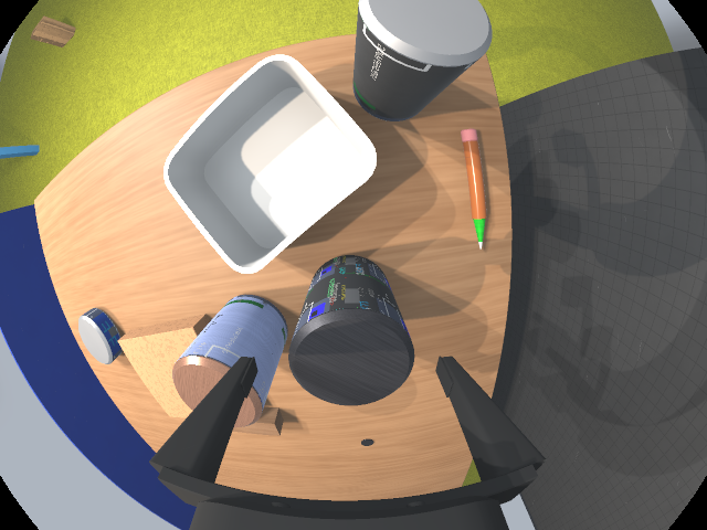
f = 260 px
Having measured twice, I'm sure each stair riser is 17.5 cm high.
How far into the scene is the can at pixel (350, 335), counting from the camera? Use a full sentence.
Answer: The can at pixel (350, 335) has a depth from the camera of 13 cm.
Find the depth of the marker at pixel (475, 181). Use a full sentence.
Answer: The camera is separated from the marker at pixel (475, 181) by 19.8 cm.
